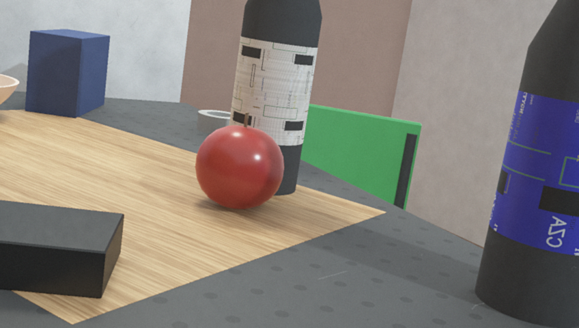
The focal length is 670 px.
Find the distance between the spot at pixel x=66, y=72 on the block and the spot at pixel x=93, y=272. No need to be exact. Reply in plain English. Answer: 0.44 meters
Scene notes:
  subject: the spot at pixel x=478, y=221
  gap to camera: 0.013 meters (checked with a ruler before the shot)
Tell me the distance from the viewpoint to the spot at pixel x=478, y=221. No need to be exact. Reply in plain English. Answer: Roughly 3.74 meters. The 0.013 meters figure must have the wrong number or unit.
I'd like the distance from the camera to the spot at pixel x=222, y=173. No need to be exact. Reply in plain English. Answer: It's roughly 0.44 meters from the lens.
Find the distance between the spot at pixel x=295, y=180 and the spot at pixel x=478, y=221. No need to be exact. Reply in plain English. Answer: Close to 3.39 meters.
